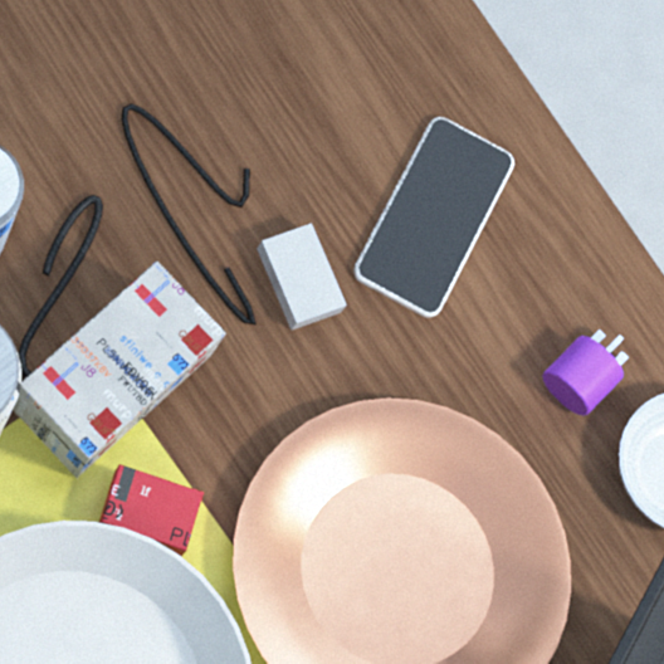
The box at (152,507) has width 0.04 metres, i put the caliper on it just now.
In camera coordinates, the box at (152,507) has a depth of 2.1 metres.
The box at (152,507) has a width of 0.04 metres.
